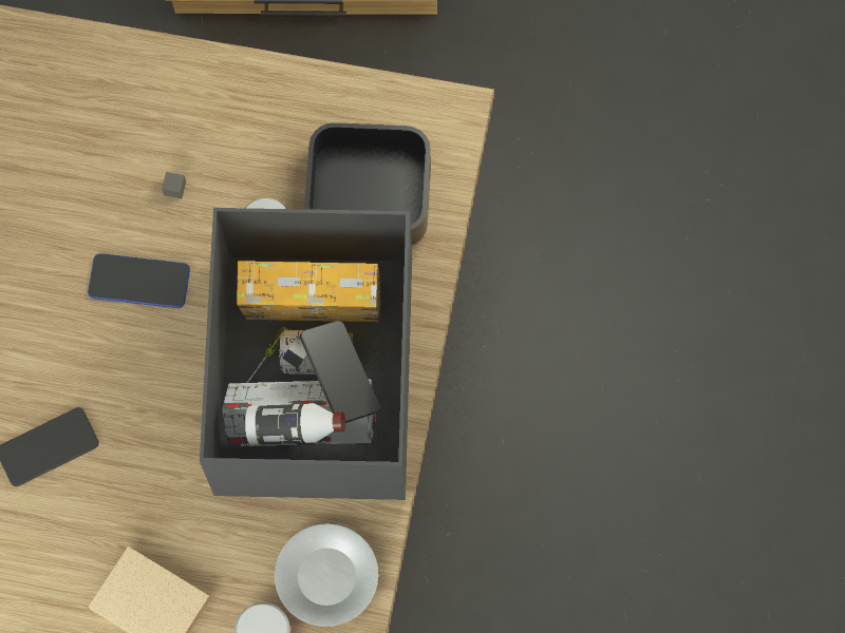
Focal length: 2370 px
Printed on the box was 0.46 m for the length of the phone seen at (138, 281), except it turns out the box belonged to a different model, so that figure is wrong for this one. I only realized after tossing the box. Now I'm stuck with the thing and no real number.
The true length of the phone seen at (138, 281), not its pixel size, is 0.16 m.
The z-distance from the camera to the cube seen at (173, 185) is 3.84 m.
